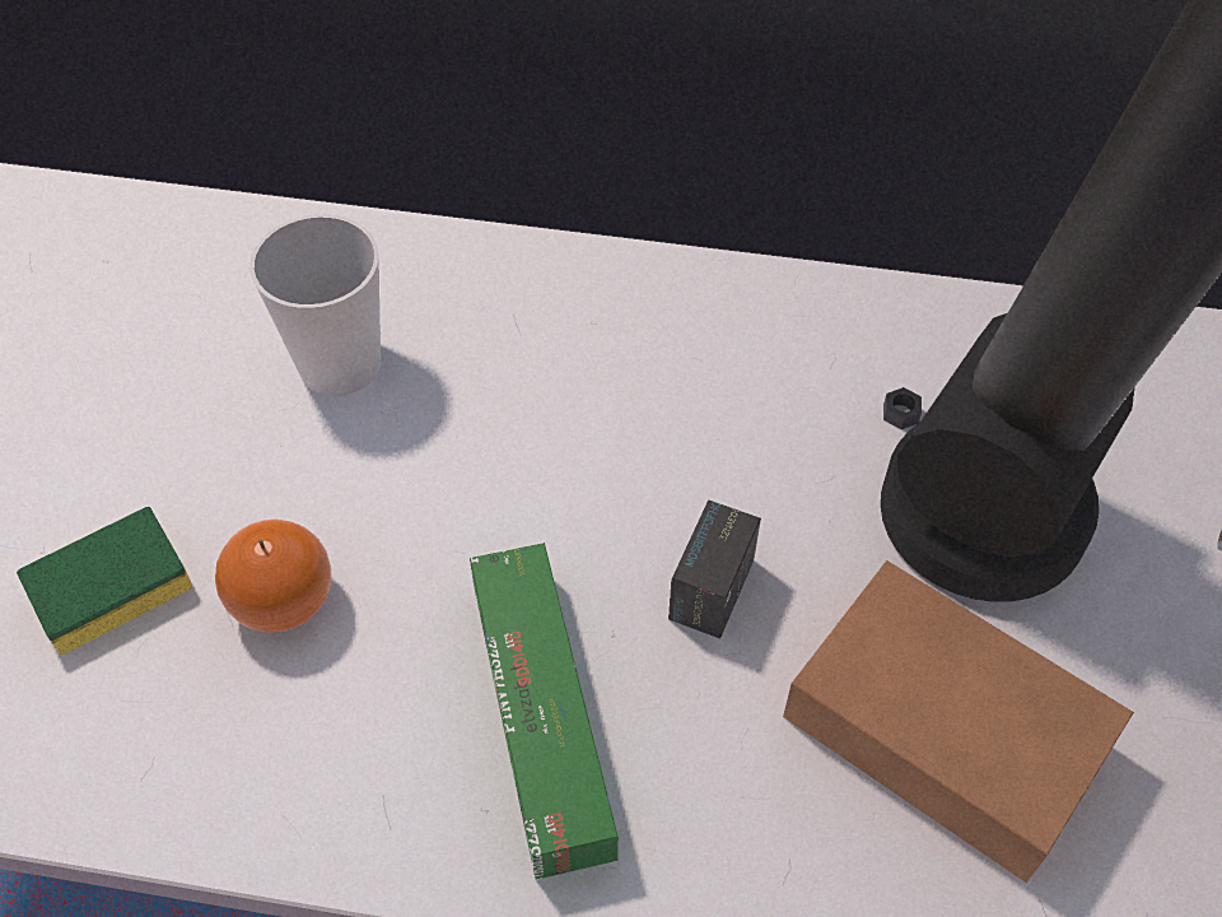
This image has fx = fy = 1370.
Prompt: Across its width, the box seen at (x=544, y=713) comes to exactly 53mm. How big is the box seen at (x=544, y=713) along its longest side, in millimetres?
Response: 218mm end to end.

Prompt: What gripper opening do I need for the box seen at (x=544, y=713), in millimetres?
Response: 53mm wide.

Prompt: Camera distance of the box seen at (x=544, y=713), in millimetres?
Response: The depth is 869mm.

